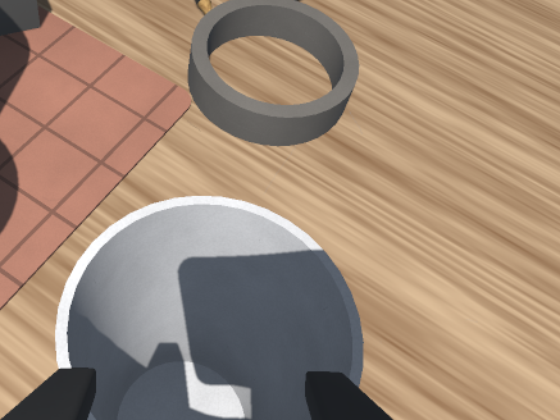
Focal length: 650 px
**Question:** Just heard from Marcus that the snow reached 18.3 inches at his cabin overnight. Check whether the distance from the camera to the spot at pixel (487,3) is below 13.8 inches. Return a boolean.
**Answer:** False

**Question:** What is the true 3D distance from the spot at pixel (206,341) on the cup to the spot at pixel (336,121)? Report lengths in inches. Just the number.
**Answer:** 6.2

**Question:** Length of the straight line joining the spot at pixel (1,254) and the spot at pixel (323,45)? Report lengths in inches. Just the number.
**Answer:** 8.4

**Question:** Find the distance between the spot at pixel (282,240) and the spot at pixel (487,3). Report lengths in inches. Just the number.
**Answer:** 12.8

